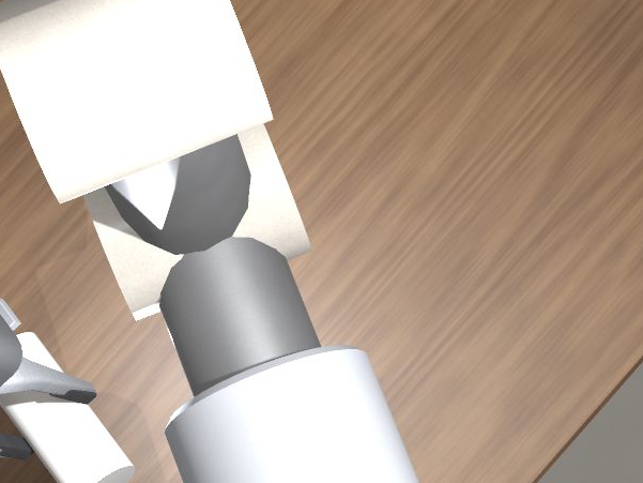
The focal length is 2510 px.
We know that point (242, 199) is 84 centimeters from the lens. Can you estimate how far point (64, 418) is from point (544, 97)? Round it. Straight line: 30 centimeters.
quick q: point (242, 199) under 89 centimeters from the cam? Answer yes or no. Yes
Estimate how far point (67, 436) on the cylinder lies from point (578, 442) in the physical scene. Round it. It comes to 102 centimeters.
